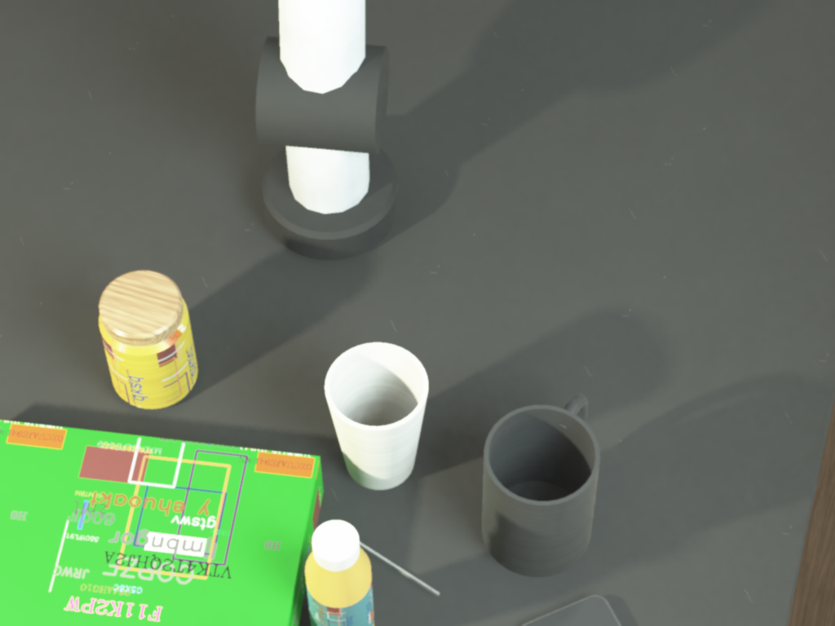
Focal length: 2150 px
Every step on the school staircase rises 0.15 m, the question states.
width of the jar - 0.06 m
